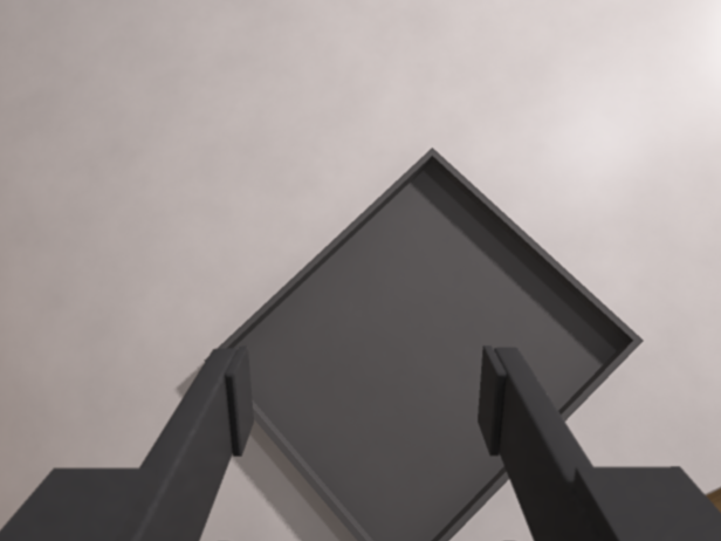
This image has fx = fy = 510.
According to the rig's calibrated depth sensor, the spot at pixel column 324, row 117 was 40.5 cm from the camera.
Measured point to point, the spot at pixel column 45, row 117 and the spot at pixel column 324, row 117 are 23.4 cm apart.
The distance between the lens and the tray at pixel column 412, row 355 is 35.9 cm.
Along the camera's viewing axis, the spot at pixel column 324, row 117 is 40.5 cm out.
